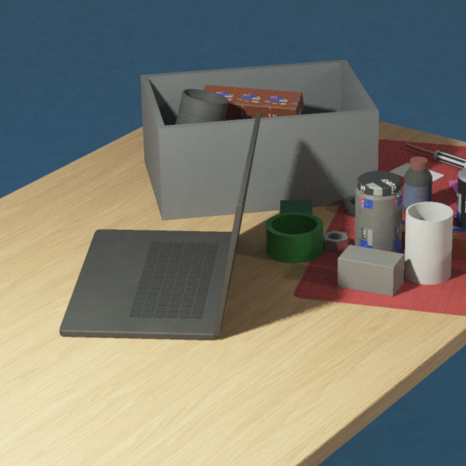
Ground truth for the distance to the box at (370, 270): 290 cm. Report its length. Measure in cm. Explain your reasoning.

Distance = 290.0 cm (from the question)
Opposite edges: (338, 265), (403, 276)
Apparent size = √((403 - 338)² + (276 - 265)²) = 66 px
Focal length ≈ 1810 px
Actual size = distance × apparent size / focal length = 290.0 × 66 / 1810 = 10.6 cm
